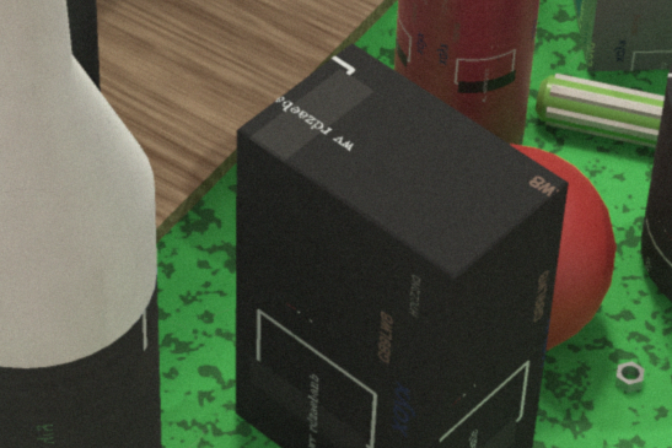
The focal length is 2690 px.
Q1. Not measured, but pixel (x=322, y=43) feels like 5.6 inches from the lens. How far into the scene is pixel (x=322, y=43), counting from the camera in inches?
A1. 43

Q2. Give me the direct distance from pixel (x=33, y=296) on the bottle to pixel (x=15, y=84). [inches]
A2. 2.7

